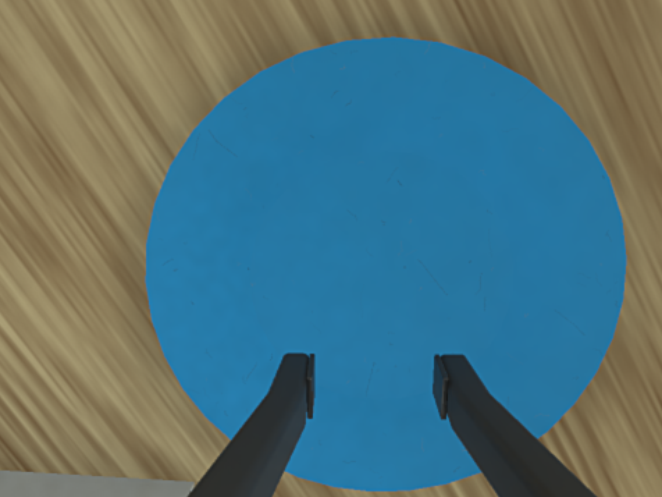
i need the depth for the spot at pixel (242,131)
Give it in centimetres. Maybe 24.2 cm.
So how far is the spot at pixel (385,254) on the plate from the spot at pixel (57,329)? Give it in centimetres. Roughly 17.6 cm.
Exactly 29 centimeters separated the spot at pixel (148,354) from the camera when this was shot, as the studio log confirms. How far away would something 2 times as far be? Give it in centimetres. That would be 58 cm.
